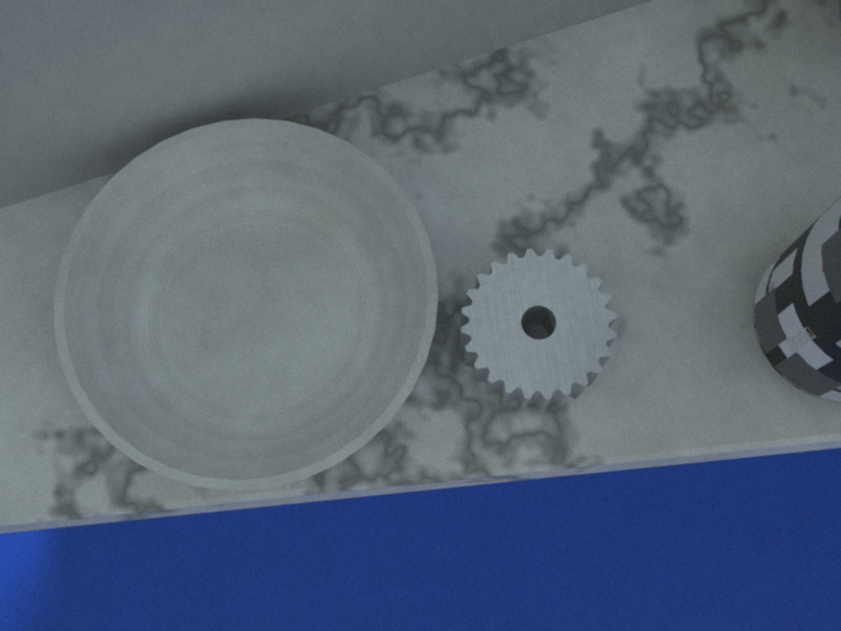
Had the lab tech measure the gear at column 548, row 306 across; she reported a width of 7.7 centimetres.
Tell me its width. 7.7 centimetres
